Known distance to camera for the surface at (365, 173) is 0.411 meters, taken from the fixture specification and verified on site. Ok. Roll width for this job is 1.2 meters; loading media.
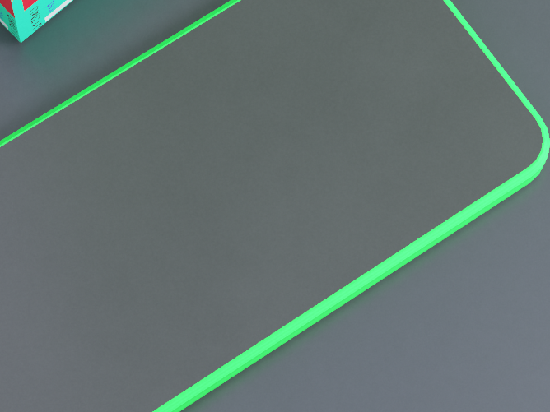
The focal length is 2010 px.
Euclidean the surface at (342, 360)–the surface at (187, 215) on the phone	0.043 meters
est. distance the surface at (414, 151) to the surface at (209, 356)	0.06 meters
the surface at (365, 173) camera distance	0.411 meters
